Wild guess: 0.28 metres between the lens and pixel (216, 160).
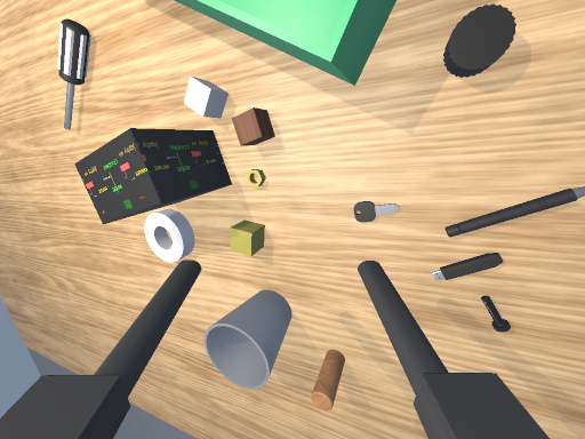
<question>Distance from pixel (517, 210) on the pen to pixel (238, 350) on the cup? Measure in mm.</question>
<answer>282</answer>
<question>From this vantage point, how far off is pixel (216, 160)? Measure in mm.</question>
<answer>253</answer>
